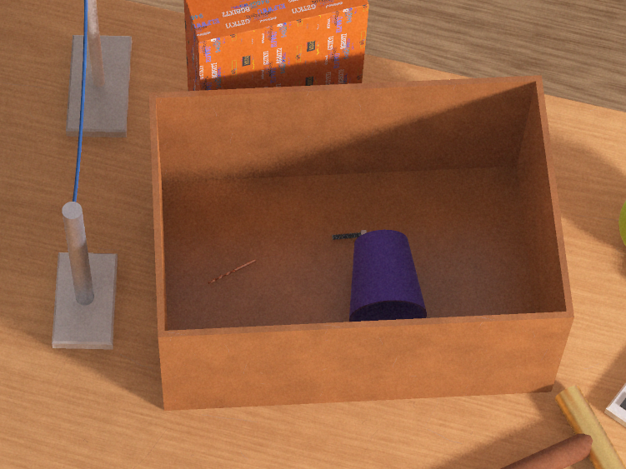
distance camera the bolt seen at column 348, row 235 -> roughly 2.21m
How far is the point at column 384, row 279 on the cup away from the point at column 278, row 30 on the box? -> roughly 0.26m
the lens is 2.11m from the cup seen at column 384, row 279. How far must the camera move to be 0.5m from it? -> 1.61m
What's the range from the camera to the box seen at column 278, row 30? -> roughly 2.07m
